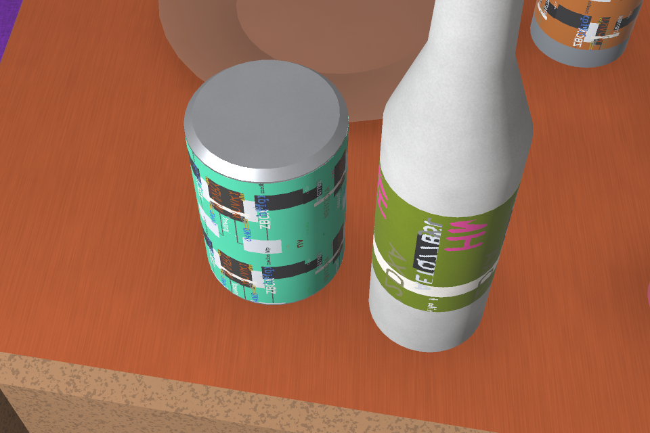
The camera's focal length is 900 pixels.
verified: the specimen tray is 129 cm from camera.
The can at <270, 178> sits 38 cm from the camera.
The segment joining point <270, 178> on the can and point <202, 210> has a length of 6 cm.
